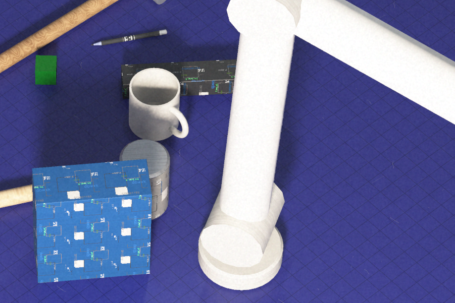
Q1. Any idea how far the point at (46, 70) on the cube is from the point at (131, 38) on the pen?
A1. 0.16 m

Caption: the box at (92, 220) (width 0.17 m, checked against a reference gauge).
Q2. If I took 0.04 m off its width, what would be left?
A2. 0.13 m

